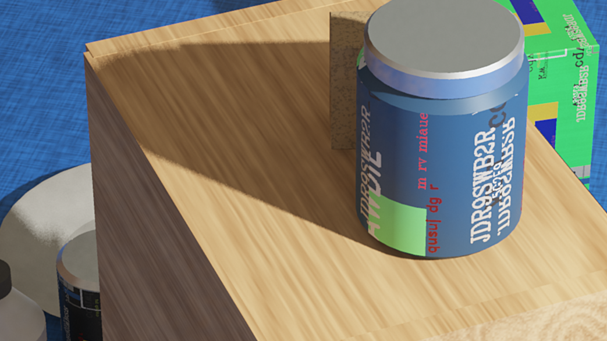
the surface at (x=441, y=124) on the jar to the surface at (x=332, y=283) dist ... 4 inches
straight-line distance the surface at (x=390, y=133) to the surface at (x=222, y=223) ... 4 inches
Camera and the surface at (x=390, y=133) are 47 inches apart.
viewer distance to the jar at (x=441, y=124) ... 46 inches
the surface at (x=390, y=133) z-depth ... 47 inches
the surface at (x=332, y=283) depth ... 48 inches
